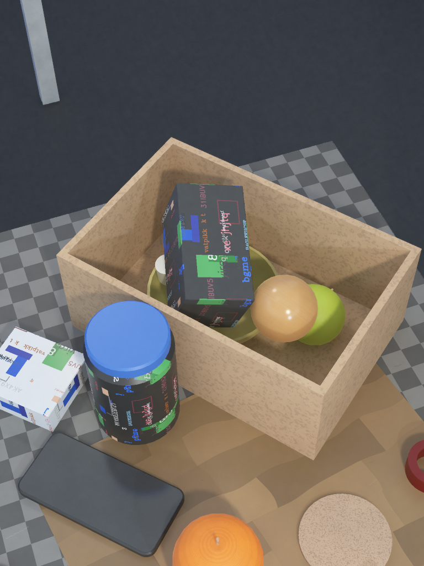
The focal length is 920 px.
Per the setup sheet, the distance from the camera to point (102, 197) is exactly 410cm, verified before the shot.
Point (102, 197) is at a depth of 410cm.
